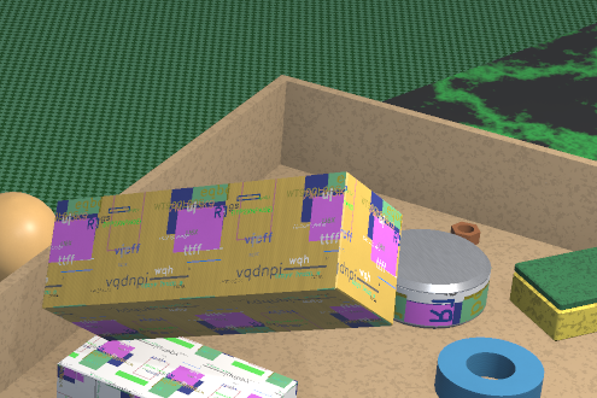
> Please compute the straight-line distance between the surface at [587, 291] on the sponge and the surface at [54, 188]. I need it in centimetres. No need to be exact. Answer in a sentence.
The Euclidean distance from the surface at [587, 291] on the sponge to the surface at [54, 188] measures 157 cm.
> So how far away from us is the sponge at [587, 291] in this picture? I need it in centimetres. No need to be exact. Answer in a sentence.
The scene depth at the sponge at [587, 291] is 126 cm.
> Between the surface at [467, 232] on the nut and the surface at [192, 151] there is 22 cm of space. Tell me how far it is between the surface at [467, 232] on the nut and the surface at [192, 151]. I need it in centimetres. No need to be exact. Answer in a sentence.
In the real scene, the surface at [467, 232] on the nut and the surface at [192, 151] are separated by 22 cm, point to point.
